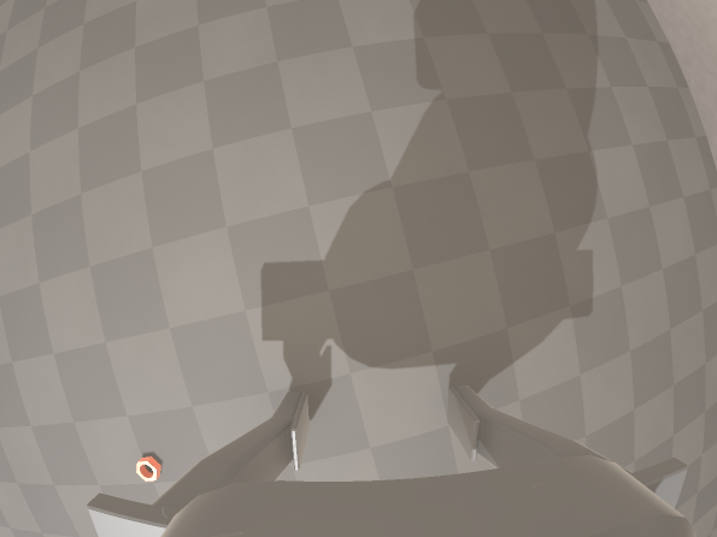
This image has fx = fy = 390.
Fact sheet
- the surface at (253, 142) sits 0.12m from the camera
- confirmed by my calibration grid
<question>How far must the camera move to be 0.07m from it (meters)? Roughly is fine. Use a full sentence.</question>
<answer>Going by the figure you gave, it's 0.05m.</answer>
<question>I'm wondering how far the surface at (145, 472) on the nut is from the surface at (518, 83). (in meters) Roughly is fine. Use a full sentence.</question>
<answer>The surface at (145, 472) on the nut and the surface at (518, 83) are 0.2m apart.</answer>
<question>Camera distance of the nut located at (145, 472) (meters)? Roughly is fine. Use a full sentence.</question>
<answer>In camera coordinates, the nut located at (145, 472) has a depth of 0.11m.</answer>
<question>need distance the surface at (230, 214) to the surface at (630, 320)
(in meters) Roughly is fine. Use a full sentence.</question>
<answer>The surface at (230, 214) and the surface at (630, 320) are 0.16m apart.</answer>
